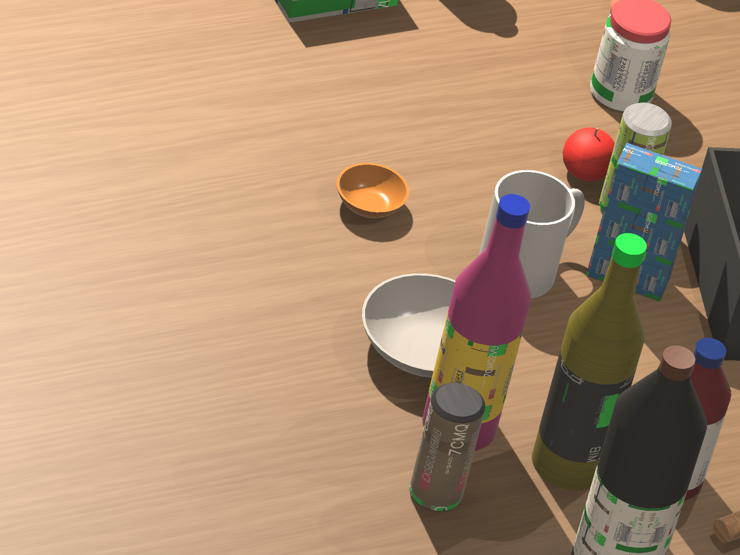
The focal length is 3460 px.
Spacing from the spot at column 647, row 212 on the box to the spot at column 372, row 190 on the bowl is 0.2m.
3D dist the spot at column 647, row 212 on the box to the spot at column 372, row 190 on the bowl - 0.2m
